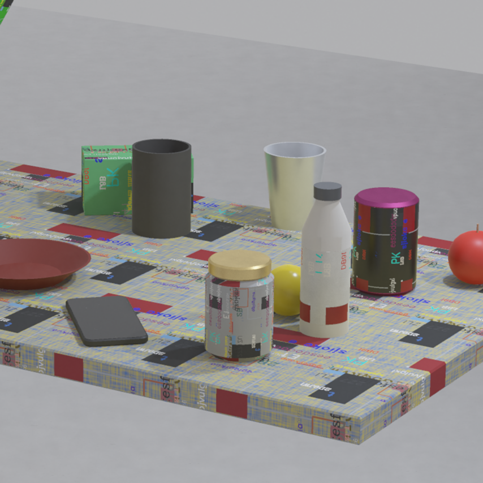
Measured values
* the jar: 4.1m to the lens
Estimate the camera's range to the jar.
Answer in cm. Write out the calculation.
Distance from the camera = 410.0 cm (from the question)
No estimate is needed, so the answer is 410.0 cm.
